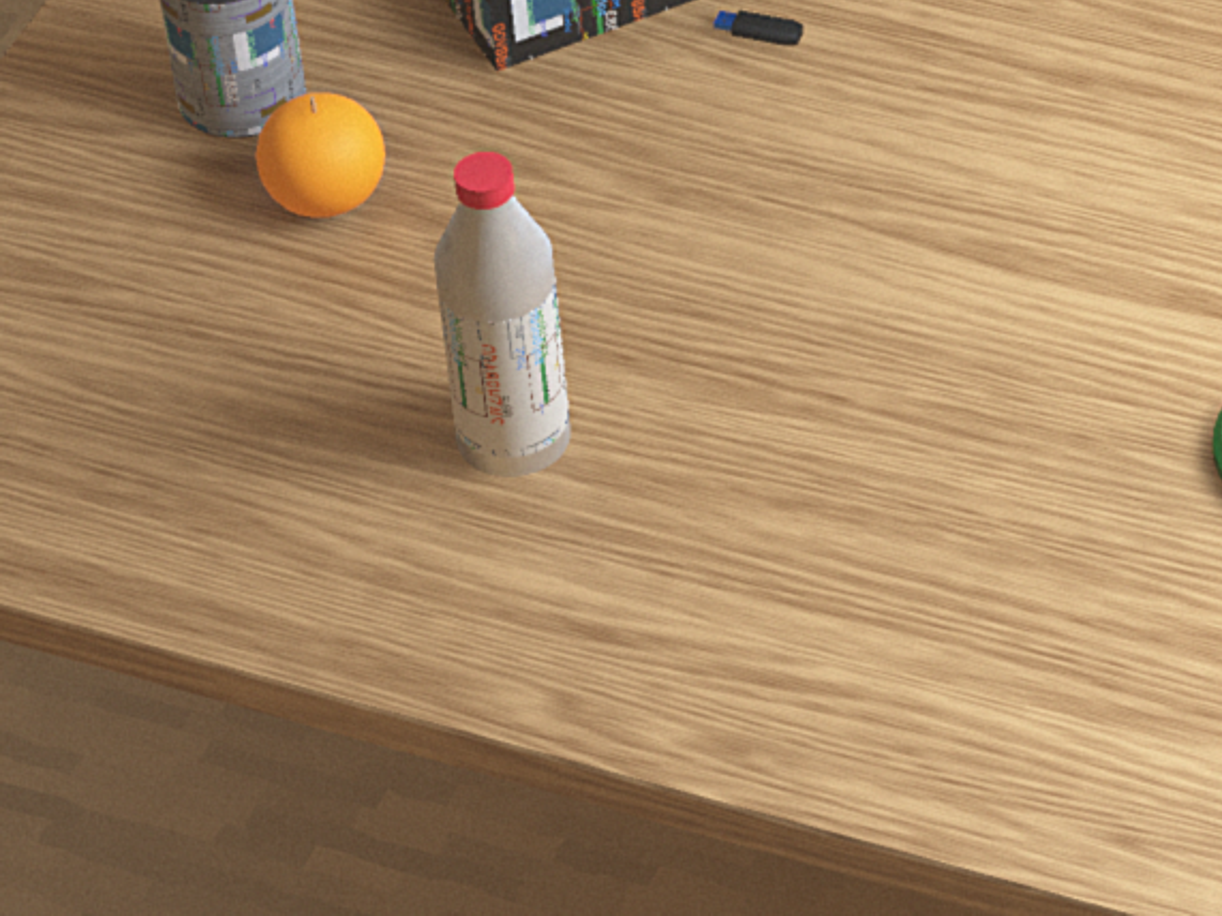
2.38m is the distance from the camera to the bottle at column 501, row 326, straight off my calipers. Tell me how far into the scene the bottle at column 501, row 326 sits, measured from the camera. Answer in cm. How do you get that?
Depth ≈ 238.0 cm, as given
So the depth is 238.0 cm.
